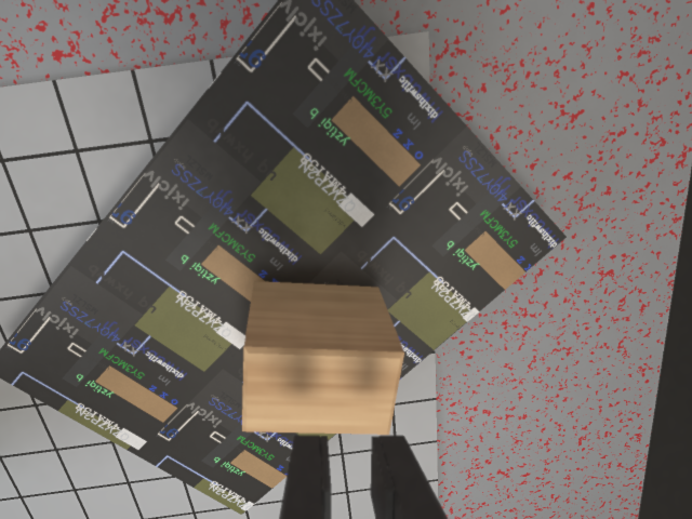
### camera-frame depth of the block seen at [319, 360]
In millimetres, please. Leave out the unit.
144

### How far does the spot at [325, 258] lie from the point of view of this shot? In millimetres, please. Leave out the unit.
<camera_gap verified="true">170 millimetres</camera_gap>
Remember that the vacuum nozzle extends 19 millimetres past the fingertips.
170

